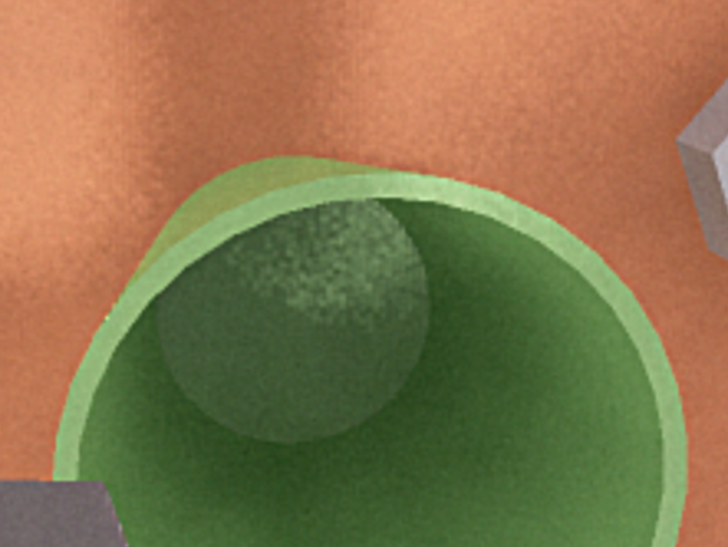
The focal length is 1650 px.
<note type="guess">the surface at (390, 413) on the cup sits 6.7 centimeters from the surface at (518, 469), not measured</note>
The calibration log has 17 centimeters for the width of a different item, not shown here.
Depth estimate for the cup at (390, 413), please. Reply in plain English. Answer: The distance between the lens and the cup at (390, 413) is 31.1 centimeters.
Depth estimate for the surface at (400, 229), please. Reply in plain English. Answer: The camera is separated from the surface at (400, 229) by 30.8 centimeters.
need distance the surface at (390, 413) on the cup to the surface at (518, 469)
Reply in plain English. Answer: Measured in 3D, the distance from the surface at (390, 413) on the cup to the surface at (518, 469) is 5.4 centimeters.
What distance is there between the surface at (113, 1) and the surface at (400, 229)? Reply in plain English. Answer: In the real scene, the surface at (113, 1) and the surface at (400, 229) are separated by 6.6 centimeters, point to point.
